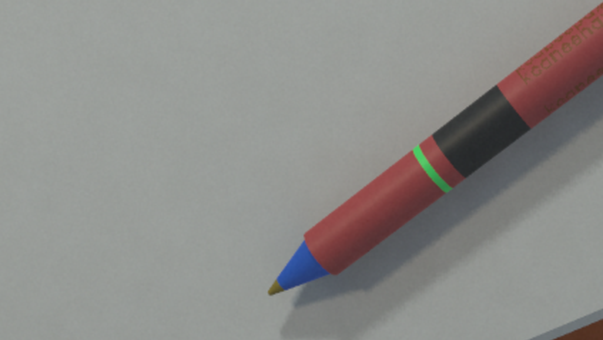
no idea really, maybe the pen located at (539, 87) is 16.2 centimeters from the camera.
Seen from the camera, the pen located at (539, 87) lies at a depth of 15.5 centimeters.
